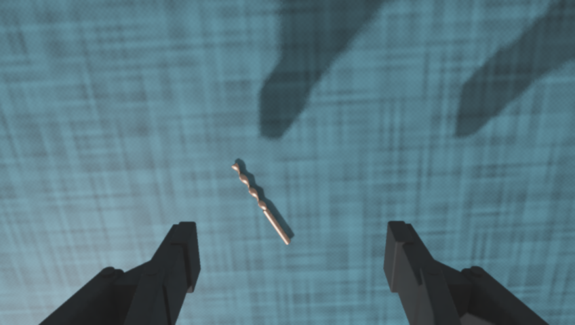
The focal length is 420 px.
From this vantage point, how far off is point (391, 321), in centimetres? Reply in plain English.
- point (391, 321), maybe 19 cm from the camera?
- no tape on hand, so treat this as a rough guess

It's roughly 25.2 cm from the lens.

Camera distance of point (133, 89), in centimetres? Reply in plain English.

About 19.9 cm from the camera.

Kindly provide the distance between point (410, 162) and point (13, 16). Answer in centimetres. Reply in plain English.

The distance is about 19.5 cm.

